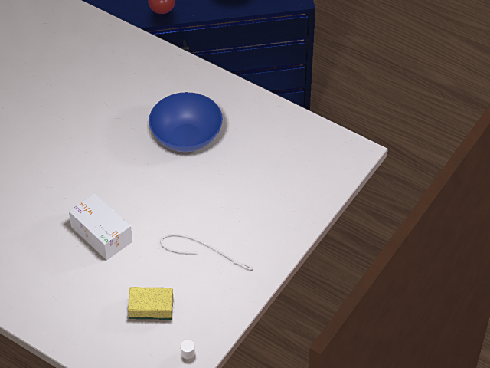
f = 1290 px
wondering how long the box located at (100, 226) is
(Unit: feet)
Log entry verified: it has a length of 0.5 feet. 0.5 feet
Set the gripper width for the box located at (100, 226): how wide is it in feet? about 0.3 feet
